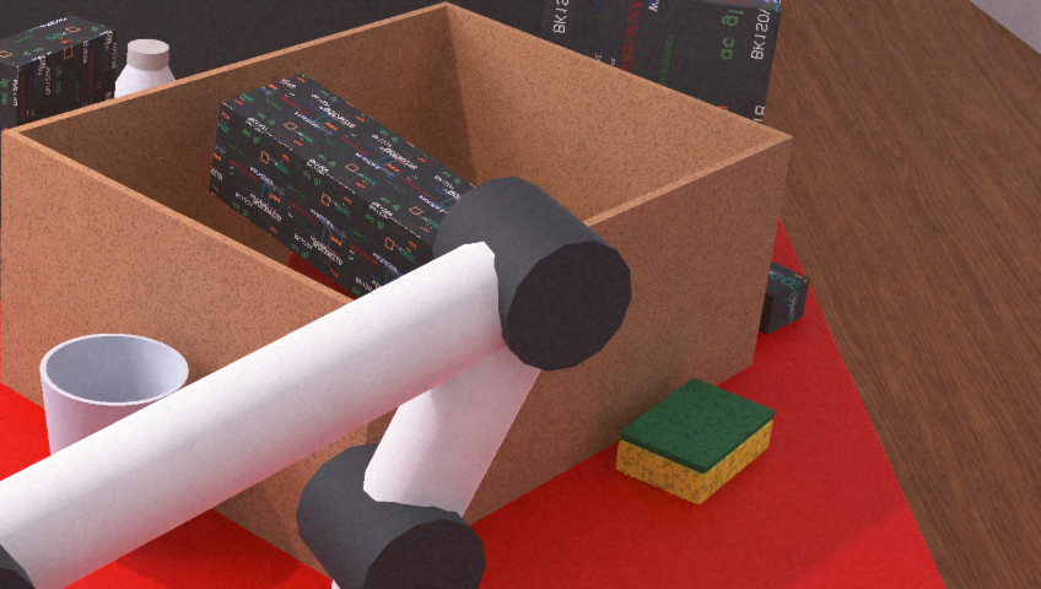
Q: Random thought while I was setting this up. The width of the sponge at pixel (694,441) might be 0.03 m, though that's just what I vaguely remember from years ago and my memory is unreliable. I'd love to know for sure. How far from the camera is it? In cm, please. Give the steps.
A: Real span ≈ 7.4 cm
Edges: (638, 418), (747, 462)
Span in pixels = √((747 - 638)² + (462 - 418)²) = 118 px
Focal length ≈ 2160 px
Depth = focal length · real span / span in pixels = 2160 · 7.4 / 118 = 135.5 cm
